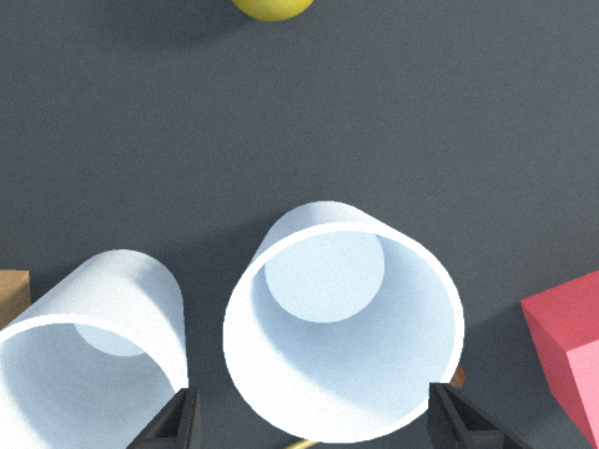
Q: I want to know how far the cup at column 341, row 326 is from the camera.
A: ~33.7 cm
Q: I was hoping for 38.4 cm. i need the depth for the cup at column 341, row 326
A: ~33.7 cm
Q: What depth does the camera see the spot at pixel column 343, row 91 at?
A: ~31.5 cm
